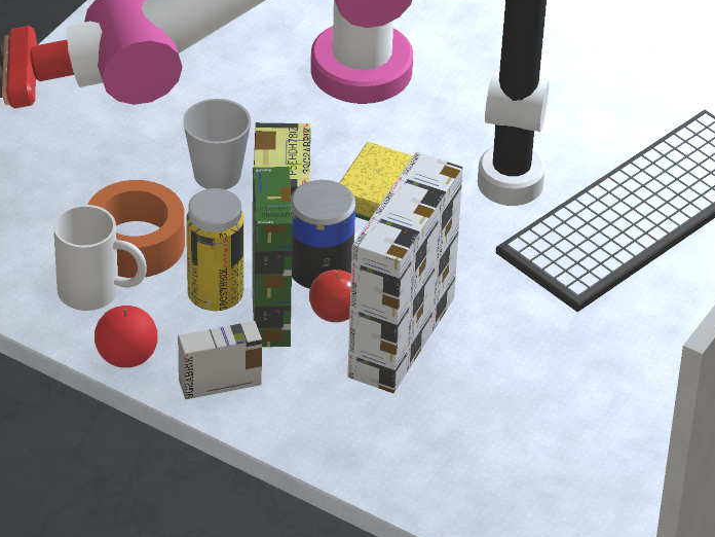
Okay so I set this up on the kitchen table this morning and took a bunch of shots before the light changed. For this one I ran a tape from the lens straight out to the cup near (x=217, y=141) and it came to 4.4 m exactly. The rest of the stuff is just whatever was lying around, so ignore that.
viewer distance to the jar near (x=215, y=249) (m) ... 4.1
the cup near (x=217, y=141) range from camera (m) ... 4.4
